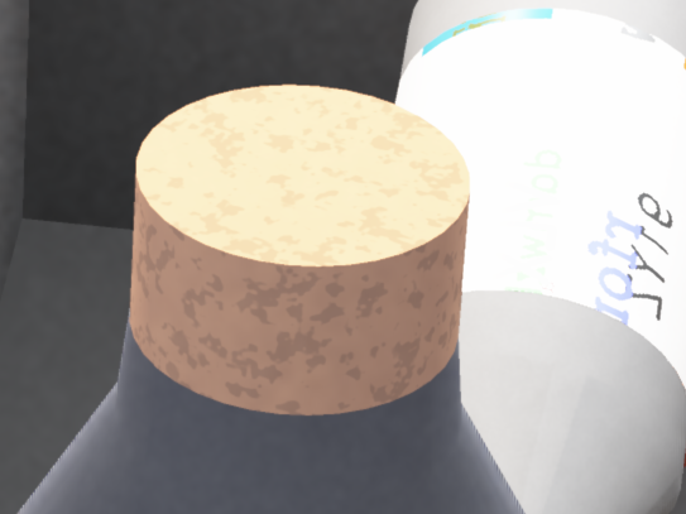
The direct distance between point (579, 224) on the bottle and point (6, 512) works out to 7in.
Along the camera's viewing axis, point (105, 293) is 42in out.
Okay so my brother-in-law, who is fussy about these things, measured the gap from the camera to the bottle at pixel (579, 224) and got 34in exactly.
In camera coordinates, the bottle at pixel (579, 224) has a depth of 34in.
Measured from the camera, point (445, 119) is 35in away.
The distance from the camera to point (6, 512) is 39in.
